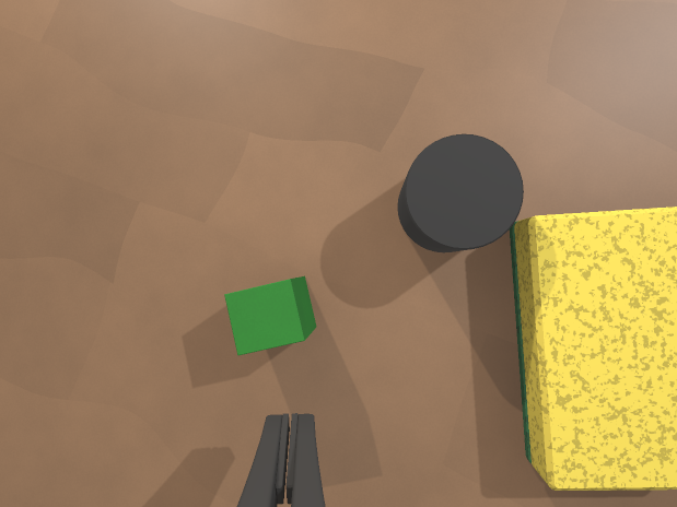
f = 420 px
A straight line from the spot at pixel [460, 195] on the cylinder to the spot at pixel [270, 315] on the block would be 3.4 inches long.
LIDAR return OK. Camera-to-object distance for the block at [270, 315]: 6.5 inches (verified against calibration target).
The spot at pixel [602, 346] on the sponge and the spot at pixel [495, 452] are 2.7 inches apart.
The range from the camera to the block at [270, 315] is 6.5 inches.
